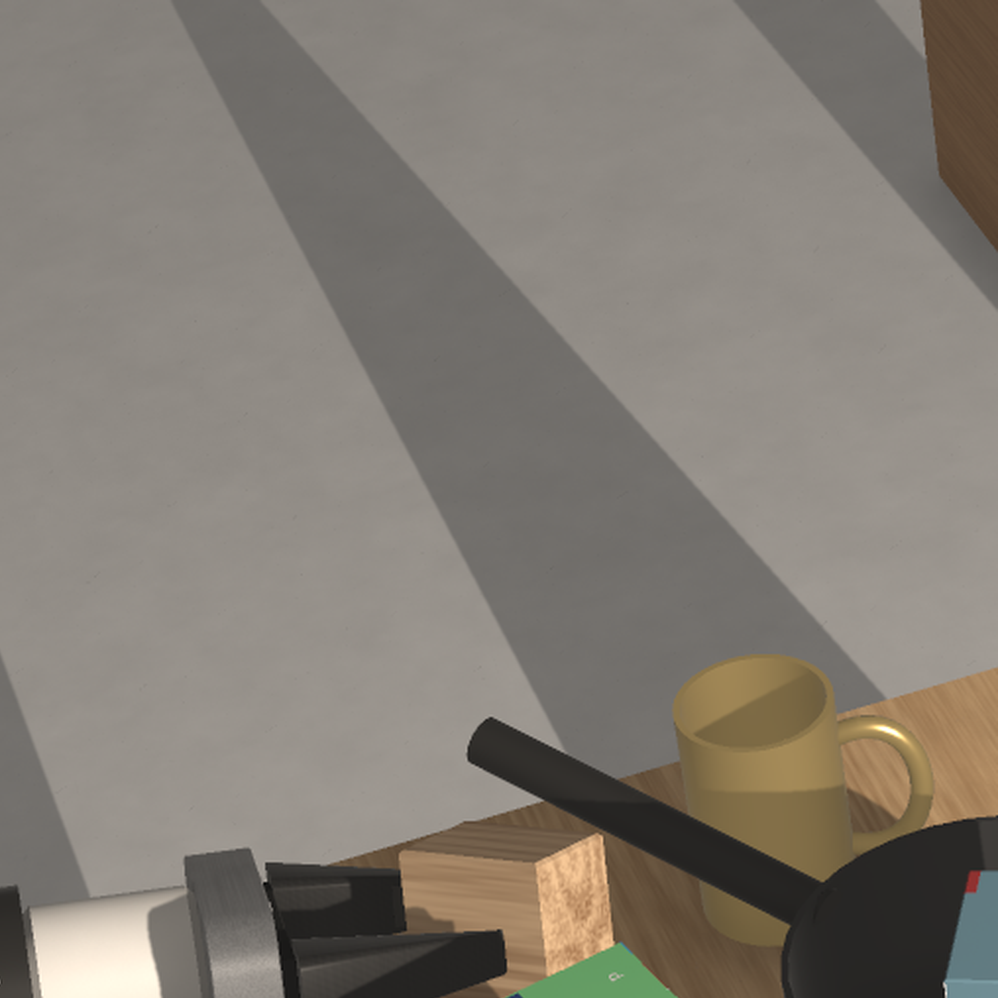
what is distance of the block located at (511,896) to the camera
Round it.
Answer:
6 feet
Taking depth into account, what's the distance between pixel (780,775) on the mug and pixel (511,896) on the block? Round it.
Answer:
1 foot
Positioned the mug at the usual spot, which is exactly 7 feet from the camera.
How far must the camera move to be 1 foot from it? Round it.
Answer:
6 feet
